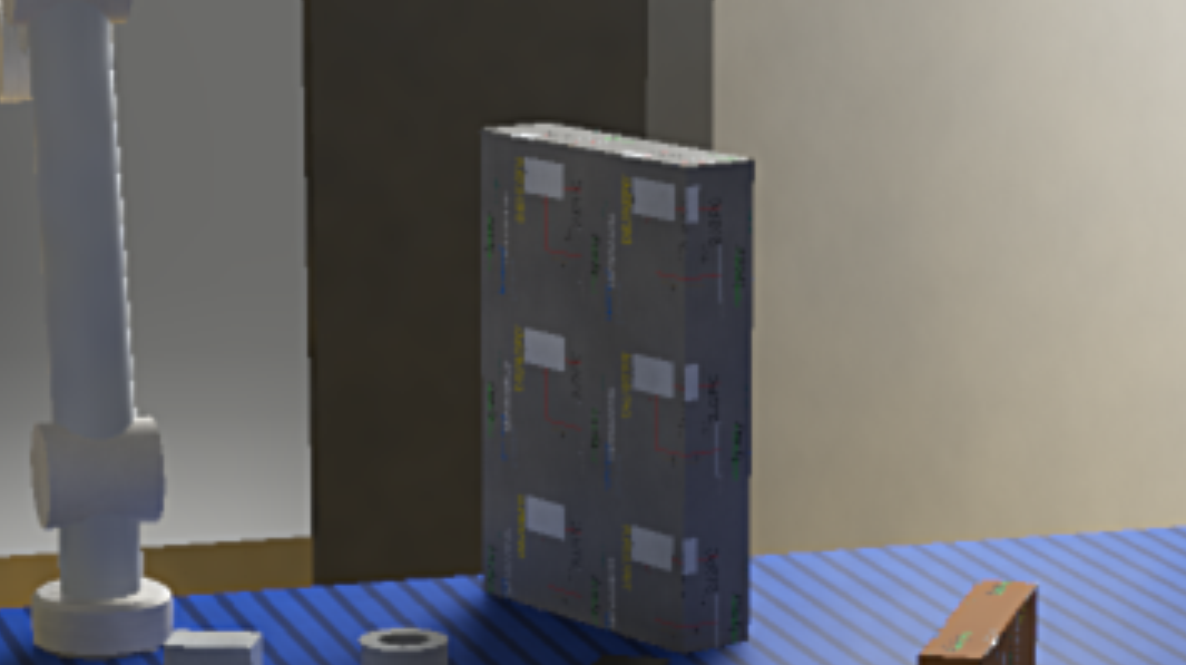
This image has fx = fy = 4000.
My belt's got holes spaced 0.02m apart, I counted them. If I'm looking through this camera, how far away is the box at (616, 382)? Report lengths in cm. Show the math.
Actual span ≈ 31.7 cm
Edges: (618, 138), (618, 629)
Span in the image = 629 - 138 = 491 px
Depth = focal length × actual span / span in the image = 4000 × 31.7 / 491 = 258.2 cm
